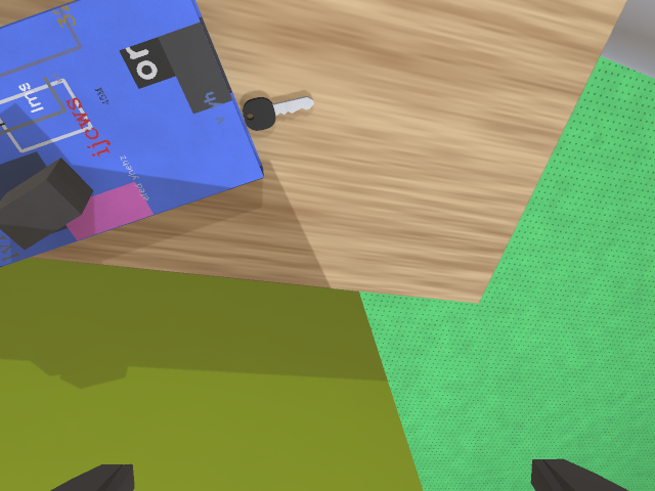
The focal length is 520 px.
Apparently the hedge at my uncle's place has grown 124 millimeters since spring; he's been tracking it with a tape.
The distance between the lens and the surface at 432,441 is 2015 millimeters.
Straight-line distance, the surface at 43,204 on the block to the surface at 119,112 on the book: 63 millimeters.
